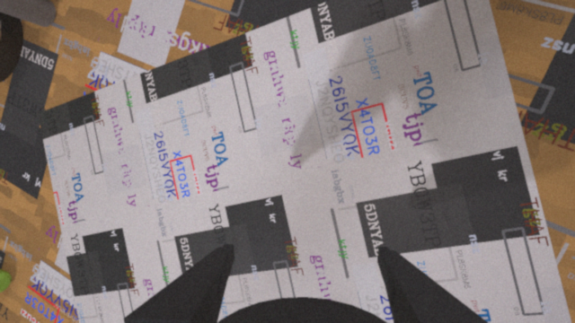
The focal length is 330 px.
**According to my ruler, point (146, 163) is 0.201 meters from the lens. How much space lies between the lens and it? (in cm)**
20.1 cm

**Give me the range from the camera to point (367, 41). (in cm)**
About 15.9 cm

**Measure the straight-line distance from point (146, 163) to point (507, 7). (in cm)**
About 19.9 cm

